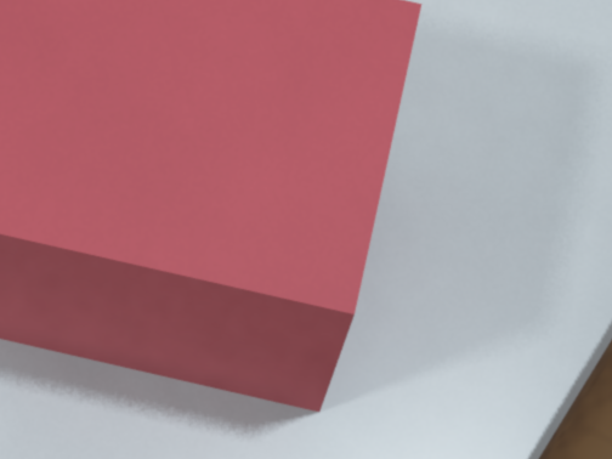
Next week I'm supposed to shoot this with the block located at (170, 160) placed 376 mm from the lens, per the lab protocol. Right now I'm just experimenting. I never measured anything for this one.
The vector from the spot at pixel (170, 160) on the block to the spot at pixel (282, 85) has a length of 20 mm.
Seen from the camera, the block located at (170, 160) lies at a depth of 324 mm.
